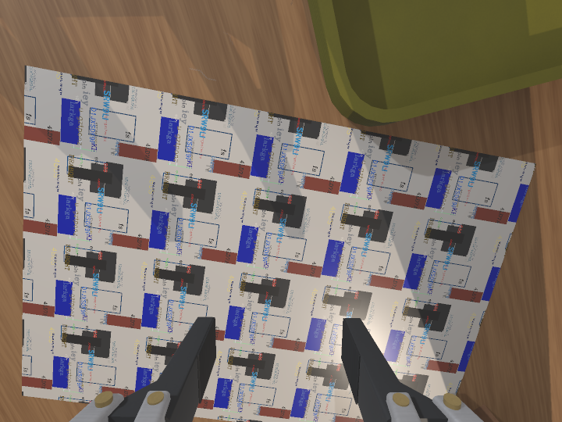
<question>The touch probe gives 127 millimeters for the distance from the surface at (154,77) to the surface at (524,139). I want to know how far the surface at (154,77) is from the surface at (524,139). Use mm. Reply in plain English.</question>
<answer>127 millimeters</answer>
